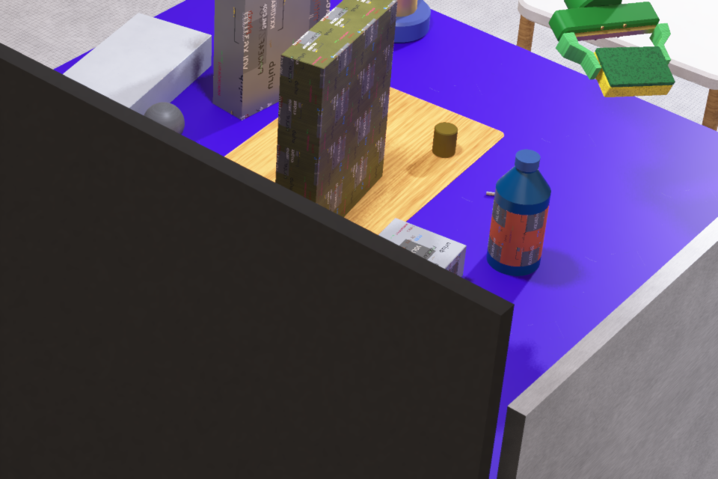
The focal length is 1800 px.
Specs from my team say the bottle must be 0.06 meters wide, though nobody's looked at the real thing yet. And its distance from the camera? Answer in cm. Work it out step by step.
Physical size ≈ 6.7 cm
Edges: (493, 208), (547, 216)
Size in the image = √((547 − 493)² + (216 − 208)²) = 55 px
Distance = focal length × physical size / size in the image = 1800 × 6.7 / 55 = 219.3 cm
